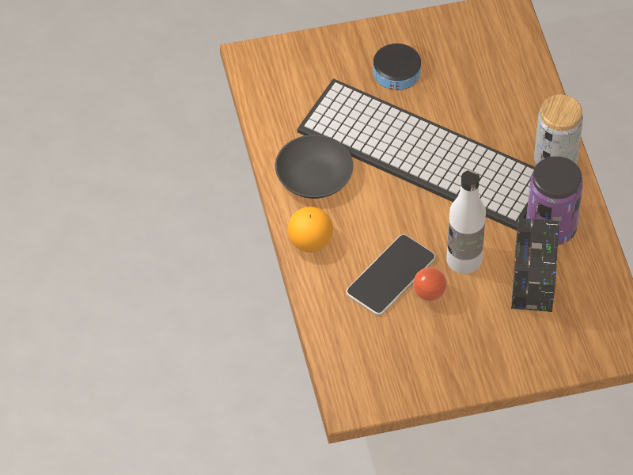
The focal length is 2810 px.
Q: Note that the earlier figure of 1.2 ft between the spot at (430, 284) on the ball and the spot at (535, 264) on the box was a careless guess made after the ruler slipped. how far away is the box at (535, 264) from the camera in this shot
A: 15.3 ft
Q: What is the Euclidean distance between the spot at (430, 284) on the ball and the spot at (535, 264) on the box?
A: 0.6 ft
